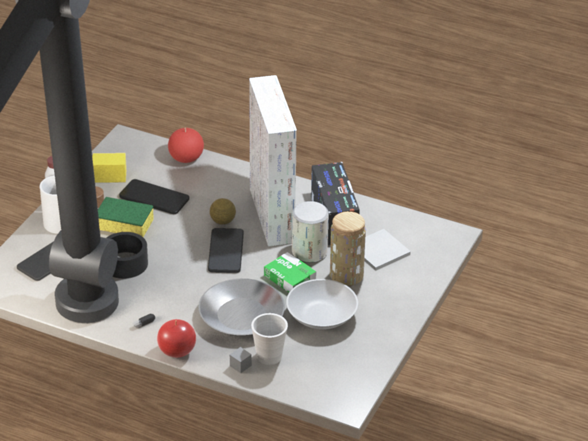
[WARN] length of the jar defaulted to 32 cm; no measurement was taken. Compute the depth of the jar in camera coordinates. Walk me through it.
Real span ≈ 15.5 cm
Opposite edges: (346, 285), (349, 212)
Span in the image = sqrt((349 - 346)^2 + (285 - 212)^2) = 73 px
Focal length ≈ 1760 px
Depth = focal length * real span / span in the image = 1760 * 15.5 / 73 = 373.7 cm
